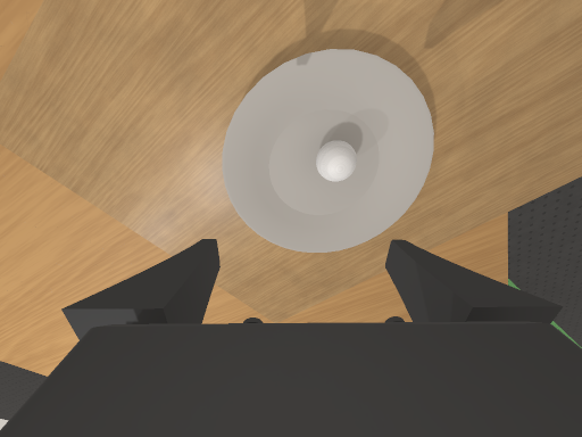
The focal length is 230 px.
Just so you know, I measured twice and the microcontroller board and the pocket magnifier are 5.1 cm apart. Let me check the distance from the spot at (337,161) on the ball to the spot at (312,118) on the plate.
5.2 cm.
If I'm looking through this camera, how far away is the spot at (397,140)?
22.9 cm.
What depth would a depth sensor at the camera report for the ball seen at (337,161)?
20.6 cm.
